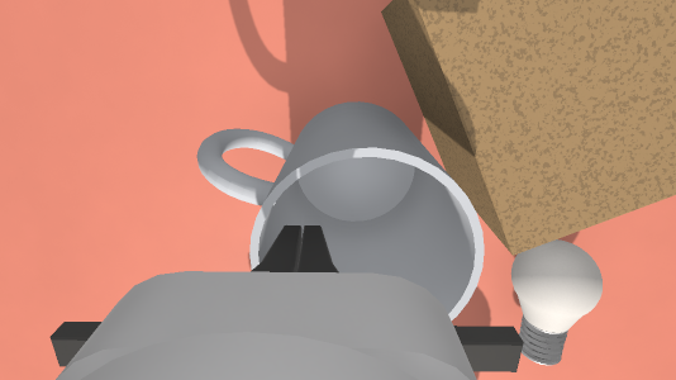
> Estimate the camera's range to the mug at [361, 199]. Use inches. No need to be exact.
Measured from the camera, the mug at [361, 199] is 9 inches away.
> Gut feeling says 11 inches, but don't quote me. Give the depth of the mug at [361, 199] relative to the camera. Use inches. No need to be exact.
The mug at [361, 199] has a depth from the camera of 9 inches.
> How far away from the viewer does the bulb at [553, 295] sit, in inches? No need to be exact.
Measured from the camera, the bulb at [553, 295] is 8 inches away.
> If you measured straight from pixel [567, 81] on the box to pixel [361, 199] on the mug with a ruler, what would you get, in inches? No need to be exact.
The direct distance between pixel [567, 81] on the box and pixel [361, 199] on the mug works out to 5 inches.
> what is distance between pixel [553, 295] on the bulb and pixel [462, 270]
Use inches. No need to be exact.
The segment joining pixel [553, 295] on the bulb and pixel [462, 270] has a length of 4 inches.
